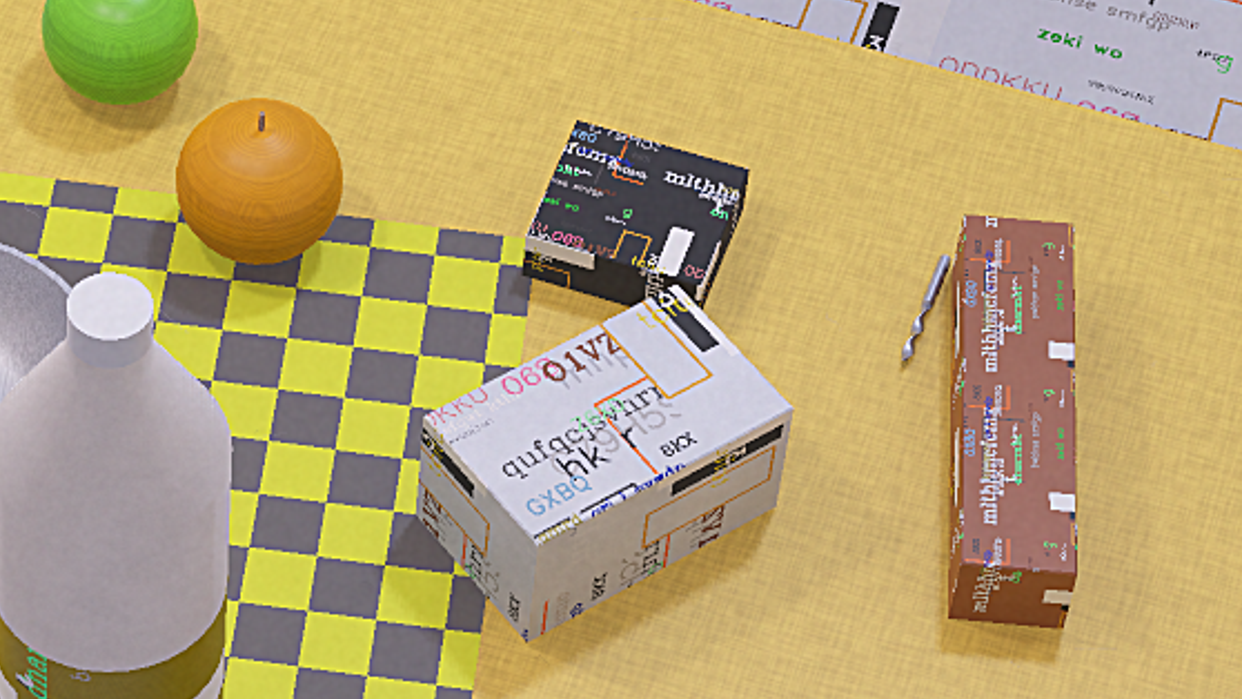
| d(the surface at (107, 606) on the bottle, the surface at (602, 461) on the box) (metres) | 0.29 |
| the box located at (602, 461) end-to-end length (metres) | 0.15 |
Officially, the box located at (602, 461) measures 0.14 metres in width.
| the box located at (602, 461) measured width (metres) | 0.14 |
